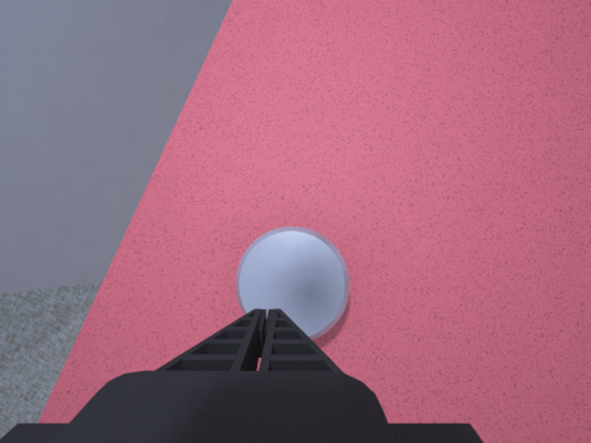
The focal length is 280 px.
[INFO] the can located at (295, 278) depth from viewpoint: 20.1 cm
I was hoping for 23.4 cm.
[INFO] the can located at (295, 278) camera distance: 20.1 cm
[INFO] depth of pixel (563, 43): 23.8 cm
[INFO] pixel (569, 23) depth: 24 cm
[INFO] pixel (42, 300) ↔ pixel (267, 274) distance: 115.8 cm
